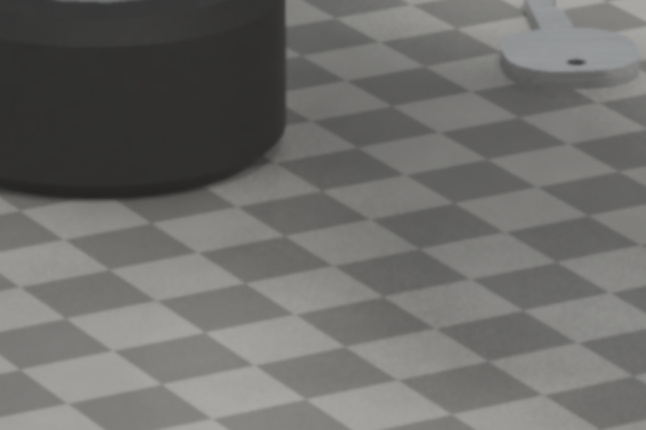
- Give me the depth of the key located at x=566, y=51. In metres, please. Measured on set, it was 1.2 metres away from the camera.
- 1.2 metres
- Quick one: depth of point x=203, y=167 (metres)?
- about 1.125 metres
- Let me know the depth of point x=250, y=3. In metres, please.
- about 1.128 metres
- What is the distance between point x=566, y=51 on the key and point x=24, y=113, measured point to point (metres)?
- about 0.139 metres
